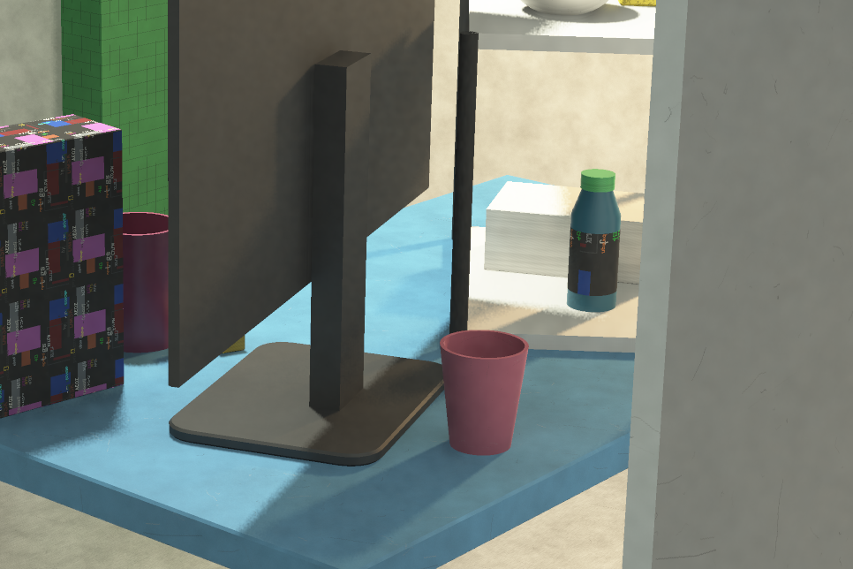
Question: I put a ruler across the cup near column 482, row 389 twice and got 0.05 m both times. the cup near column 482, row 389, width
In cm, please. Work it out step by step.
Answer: True span ≈ 5.0 cm, as given
So the width is 5.0 cm.
